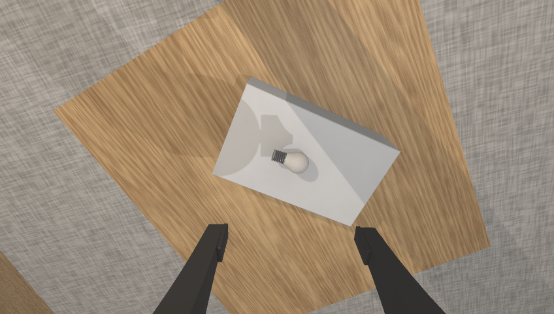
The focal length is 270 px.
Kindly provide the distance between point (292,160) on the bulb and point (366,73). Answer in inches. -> 5.1
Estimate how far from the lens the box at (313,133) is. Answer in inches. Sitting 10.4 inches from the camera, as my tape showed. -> 10.4
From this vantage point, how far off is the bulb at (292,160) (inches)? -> 10.1
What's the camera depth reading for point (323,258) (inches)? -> 15.5
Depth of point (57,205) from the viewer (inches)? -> 14.2
